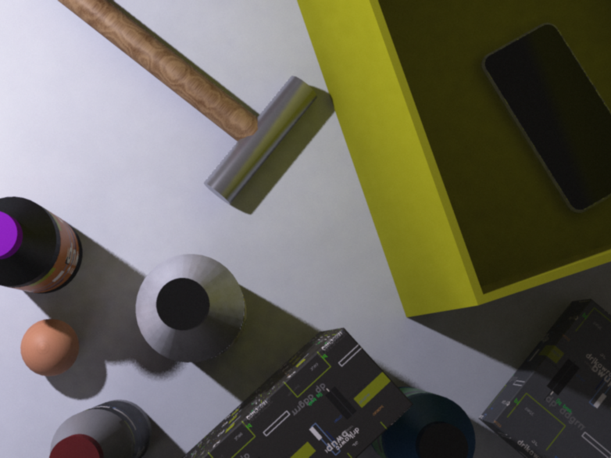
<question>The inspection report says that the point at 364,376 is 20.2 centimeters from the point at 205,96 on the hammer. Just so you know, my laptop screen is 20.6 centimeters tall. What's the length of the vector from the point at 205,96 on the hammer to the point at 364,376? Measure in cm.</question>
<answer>20.2 cm</answer>
